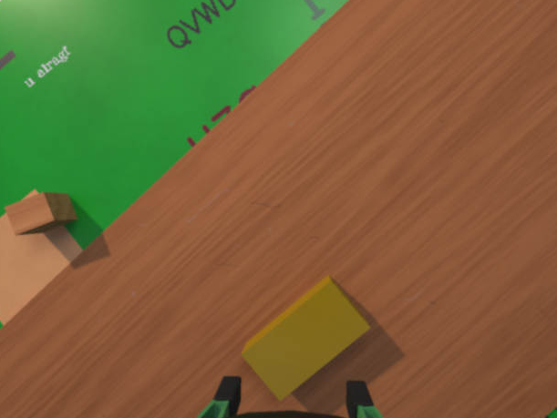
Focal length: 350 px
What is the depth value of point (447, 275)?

I'd say 21 cm.

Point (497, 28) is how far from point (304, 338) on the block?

Roughly 22 cm in a straight line.

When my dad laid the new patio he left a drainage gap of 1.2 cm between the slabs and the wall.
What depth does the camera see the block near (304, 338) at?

20 cm, roughly.

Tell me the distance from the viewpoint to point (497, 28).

Close to 21 cm.

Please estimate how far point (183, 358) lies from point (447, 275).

Around 18 cm.

